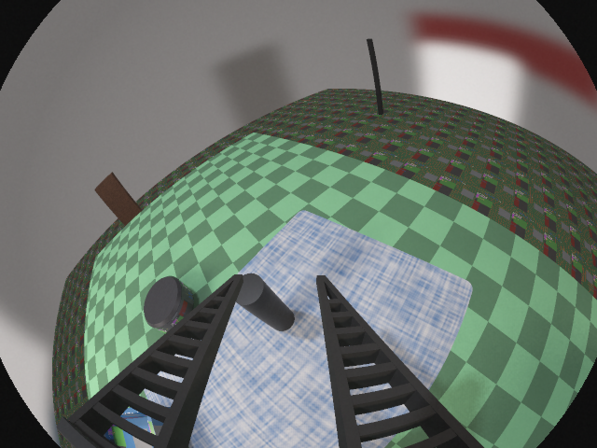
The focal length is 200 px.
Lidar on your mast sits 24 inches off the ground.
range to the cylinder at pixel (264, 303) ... 6 inches
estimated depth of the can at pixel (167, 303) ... 9 inches
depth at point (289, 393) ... 6 inches
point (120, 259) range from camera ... 16 inches
